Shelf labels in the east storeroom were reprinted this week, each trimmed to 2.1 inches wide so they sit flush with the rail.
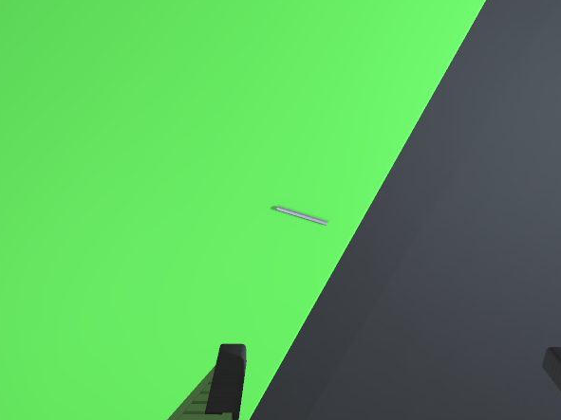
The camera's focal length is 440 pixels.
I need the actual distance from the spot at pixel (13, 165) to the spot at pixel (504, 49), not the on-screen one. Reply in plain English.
The 3D distance between the spot at pixel (13, 165) and the spot at pixel (504, 49) comes to 37.9 inches.
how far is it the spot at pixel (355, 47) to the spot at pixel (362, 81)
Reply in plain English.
From the spot at pixel (355, 47) to the spot at pixel (362, 81) it is 1 inch.
